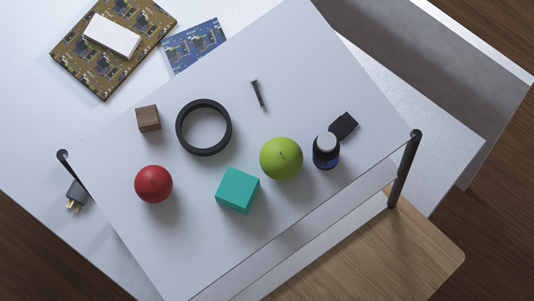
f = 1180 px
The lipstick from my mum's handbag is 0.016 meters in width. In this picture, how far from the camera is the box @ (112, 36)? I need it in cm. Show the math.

Real size ≈ 5.7 cm
Edges: (106, 48), (118, 25)
Size in pixels = √((118 − 106)² + (48 − 25)²) = 26 px
Depth = focal length × real size ÷ size in pixels = 1180 × 5.7 ÷ 26 = 258.7 cm
